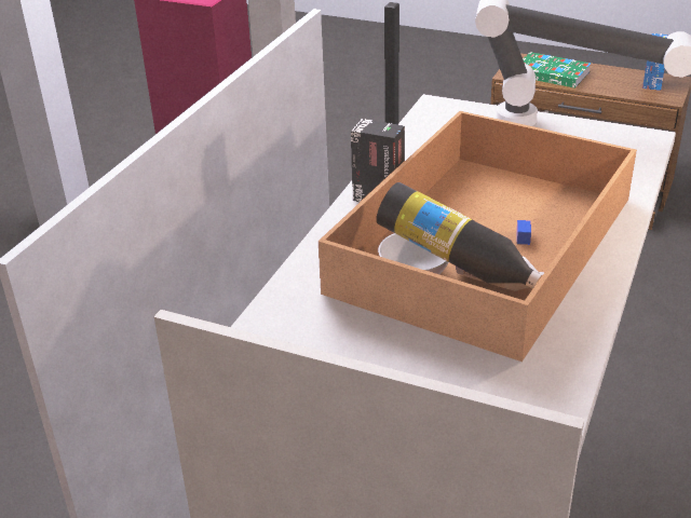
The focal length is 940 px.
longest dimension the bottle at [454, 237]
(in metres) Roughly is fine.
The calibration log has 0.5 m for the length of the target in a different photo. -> Approx. 0.3 m
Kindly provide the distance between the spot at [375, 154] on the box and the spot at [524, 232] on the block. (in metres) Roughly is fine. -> Approx. 0.3 m
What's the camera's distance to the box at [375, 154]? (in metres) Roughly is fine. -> Approx. 2 m
